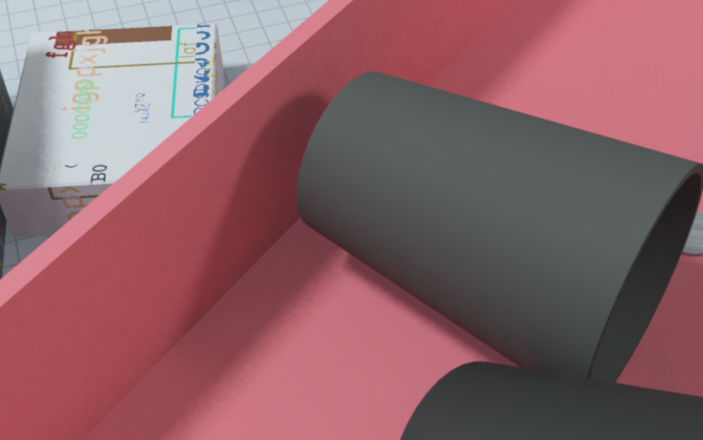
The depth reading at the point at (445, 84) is 43.9 cm.
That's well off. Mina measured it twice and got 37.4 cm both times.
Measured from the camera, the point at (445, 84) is 37.4 cm away.
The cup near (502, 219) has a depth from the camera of 25.2 cm.
